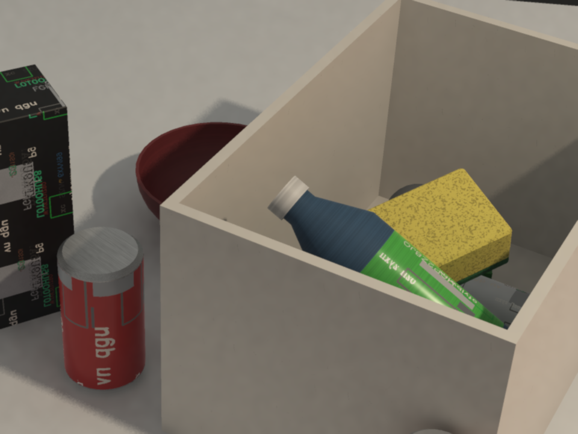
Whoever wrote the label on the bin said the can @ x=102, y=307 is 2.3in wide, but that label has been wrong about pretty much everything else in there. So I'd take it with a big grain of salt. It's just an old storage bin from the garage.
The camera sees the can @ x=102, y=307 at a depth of 39.7in.
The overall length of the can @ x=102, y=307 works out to 5.2in.
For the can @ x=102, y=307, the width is 2.5in.
